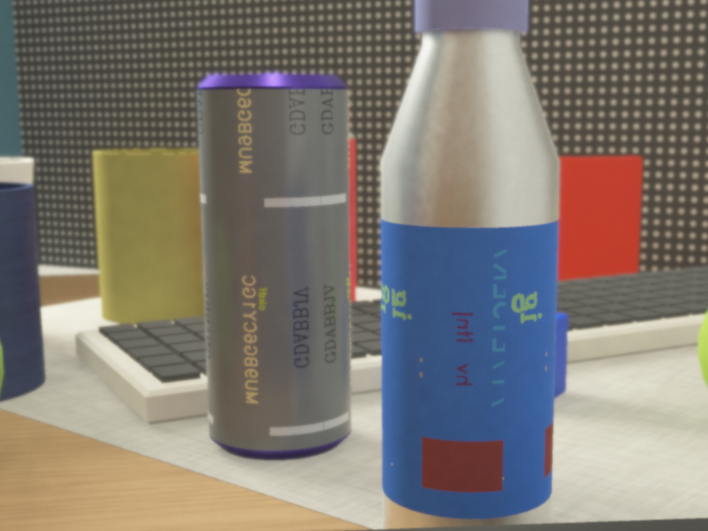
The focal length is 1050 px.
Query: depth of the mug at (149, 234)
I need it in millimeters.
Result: 596 mm
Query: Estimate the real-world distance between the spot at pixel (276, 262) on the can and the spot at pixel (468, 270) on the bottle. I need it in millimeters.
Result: 105 mm
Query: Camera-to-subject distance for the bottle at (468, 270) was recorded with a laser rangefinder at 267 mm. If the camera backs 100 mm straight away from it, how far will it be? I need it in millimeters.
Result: 367 mm
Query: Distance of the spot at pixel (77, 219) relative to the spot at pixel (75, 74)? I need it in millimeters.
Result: 670 mm
